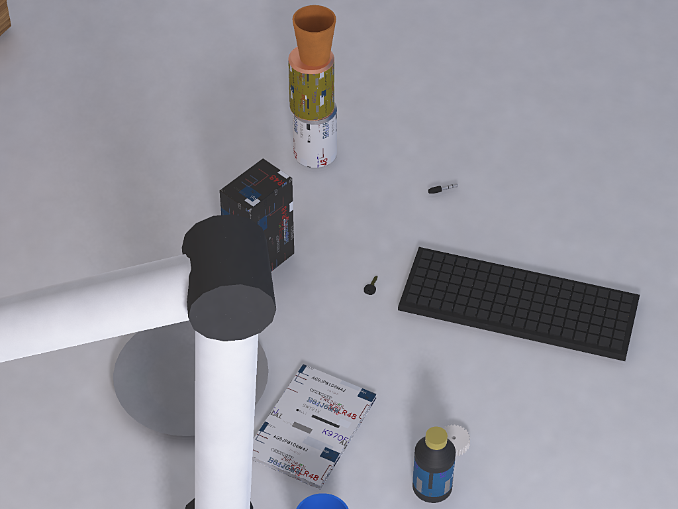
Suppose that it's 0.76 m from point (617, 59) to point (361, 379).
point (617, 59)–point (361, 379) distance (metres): 0.76
